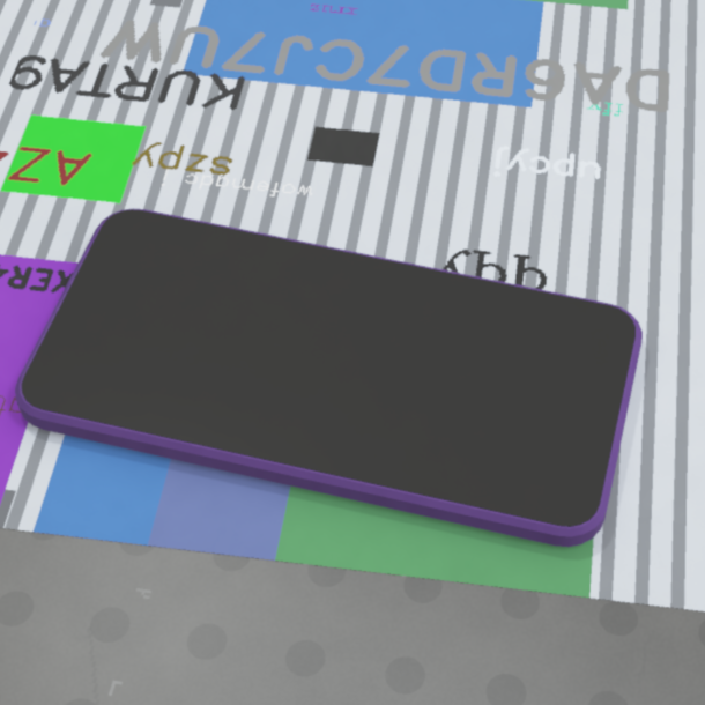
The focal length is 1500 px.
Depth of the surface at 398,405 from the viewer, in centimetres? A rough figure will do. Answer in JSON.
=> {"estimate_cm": 40}
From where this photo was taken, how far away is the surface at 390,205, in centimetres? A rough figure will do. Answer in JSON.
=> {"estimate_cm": 45}
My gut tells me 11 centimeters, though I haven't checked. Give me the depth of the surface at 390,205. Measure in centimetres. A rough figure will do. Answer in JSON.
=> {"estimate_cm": 45}
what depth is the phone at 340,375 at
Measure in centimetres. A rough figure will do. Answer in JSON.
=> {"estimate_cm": 40}
